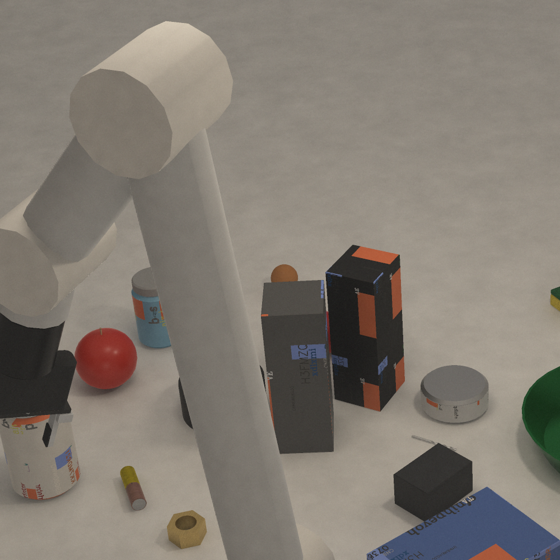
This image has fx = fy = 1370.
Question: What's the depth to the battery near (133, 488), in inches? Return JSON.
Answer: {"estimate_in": 64}

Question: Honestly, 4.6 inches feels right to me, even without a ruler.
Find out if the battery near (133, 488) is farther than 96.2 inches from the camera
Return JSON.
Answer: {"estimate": false}

